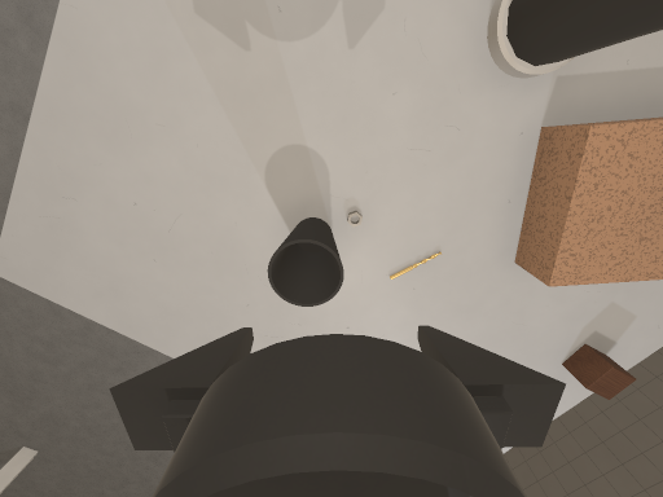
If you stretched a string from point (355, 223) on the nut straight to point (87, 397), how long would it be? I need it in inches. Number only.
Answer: 68.1
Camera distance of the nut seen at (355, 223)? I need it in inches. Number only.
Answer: 12.8
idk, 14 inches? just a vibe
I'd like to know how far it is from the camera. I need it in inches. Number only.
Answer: 12.8
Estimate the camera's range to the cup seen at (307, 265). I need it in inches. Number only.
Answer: 12.3
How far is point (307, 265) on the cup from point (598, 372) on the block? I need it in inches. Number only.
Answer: 16.4
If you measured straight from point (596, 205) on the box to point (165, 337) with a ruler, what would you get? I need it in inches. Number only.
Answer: 21.2
